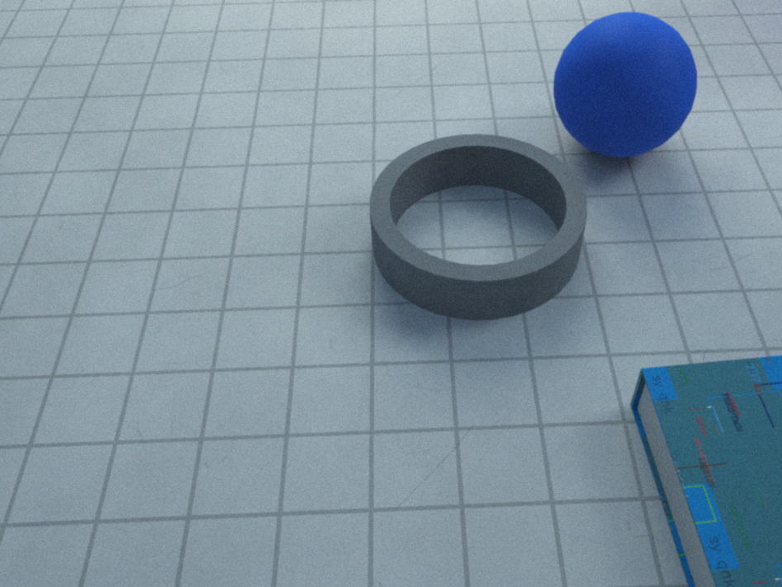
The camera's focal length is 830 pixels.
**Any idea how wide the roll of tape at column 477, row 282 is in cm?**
Approximately 8.9 cm

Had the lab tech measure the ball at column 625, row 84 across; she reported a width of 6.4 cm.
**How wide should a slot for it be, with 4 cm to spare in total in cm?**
10.4 cm

